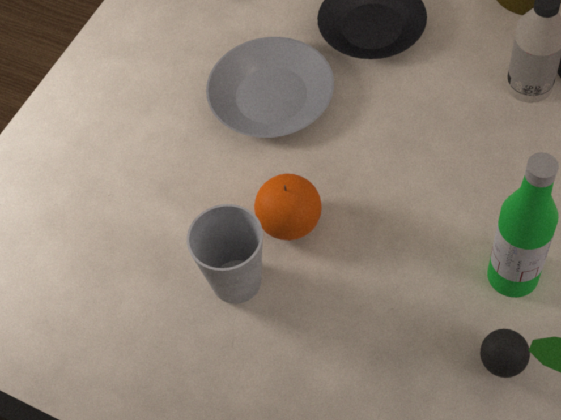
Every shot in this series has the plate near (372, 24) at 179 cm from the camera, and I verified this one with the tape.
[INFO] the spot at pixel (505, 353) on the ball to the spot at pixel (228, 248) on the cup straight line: 46 cm.
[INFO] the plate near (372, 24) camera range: 179 cm.
